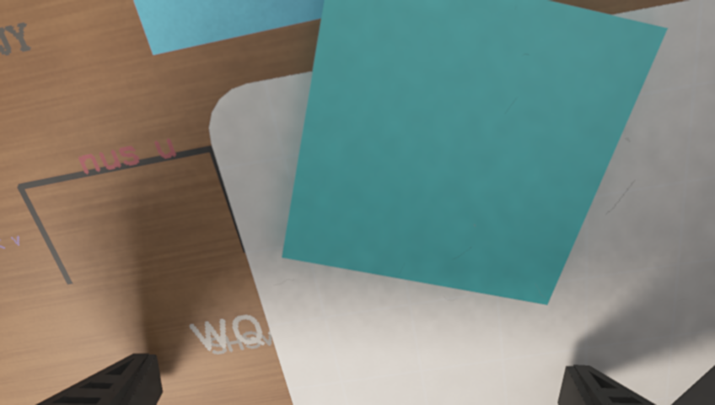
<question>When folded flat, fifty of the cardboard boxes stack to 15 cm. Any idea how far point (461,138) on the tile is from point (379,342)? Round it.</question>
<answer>6 cm</answer>
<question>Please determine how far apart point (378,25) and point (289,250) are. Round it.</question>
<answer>5 cm</answer>
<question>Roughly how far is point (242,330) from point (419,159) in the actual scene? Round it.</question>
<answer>7 cm</answer>
